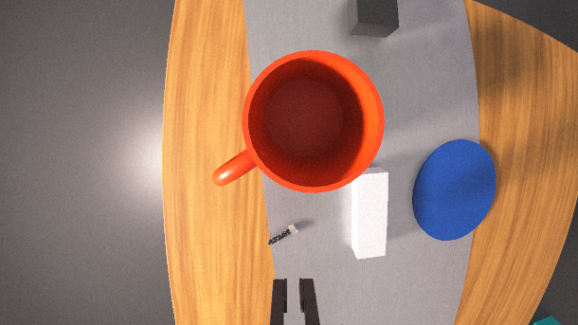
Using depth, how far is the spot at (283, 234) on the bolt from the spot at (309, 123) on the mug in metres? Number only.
0.096
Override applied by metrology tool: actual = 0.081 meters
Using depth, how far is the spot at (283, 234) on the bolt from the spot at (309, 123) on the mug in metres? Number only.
0.081
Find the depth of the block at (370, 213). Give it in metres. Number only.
0.178
